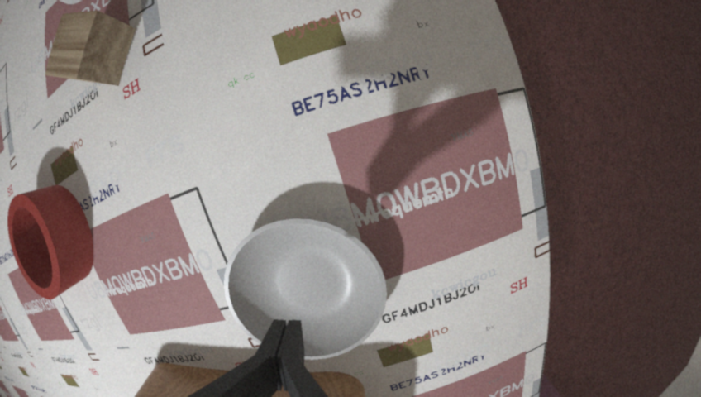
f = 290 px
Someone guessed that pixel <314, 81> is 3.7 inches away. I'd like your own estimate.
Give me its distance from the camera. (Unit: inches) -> 7
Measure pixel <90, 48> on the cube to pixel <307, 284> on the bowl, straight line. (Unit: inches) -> 9.1
